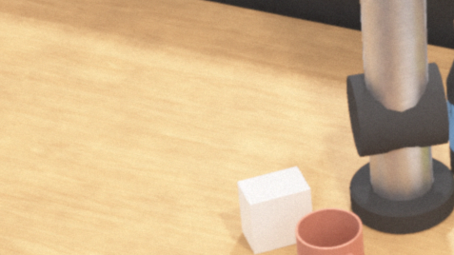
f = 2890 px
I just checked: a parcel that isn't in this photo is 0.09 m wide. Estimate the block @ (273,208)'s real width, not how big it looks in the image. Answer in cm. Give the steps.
Distance from the camera ≈ 365.5 cm
Opposite edges: (241, 219), (310, 201)
Size in pixels = √((310 − 241)² + (219 − 201)²) = 71 px
Actual size = distance from the camera × size in pixels ÷ focal length = 365.5 × 71 ÷ 2890 = 9.0 cm
